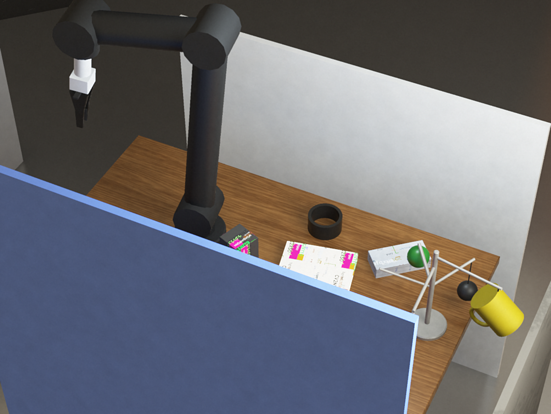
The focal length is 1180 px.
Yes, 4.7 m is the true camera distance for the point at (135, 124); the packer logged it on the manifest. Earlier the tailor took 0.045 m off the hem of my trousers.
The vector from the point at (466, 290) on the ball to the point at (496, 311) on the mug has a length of 0.2 m.
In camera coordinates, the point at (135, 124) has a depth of 4.7 m.
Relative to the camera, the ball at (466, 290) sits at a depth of 2.9 m.
